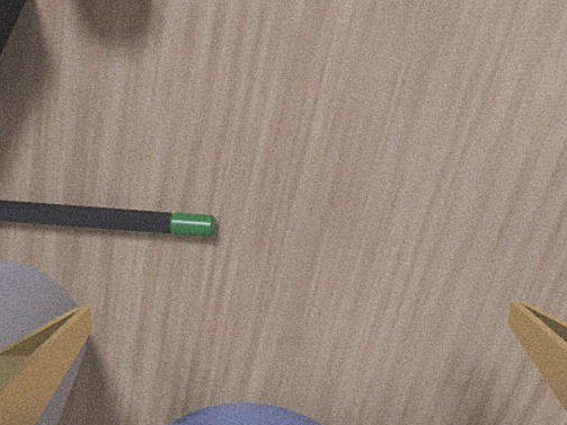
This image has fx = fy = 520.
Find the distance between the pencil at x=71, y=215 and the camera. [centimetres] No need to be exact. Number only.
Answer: 17
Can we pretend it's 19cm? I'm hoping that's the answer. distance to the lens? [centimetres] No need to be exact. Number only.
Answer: 17
